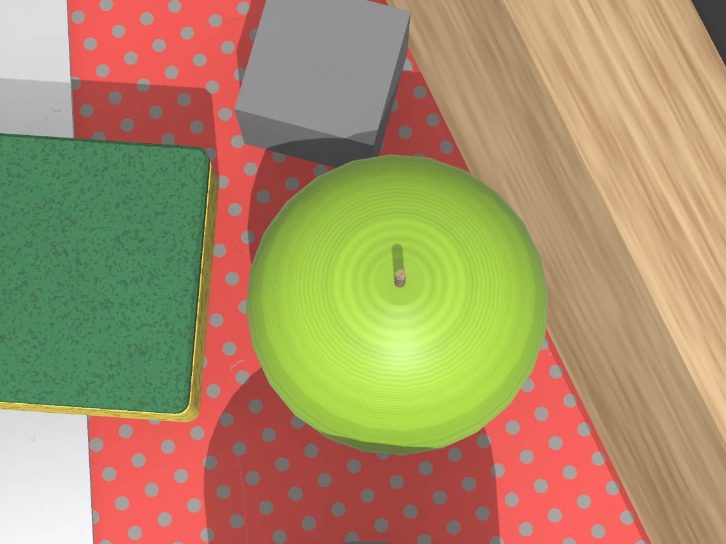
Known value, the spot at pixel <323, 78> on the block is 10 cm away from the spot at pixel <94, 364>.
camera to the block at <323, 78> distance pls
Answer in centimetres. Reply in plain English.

That's 46.1 cm.

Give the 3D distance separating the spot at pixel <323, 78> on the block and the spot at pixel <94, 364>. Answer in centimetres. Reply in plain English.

Using the given value, 10 cm.

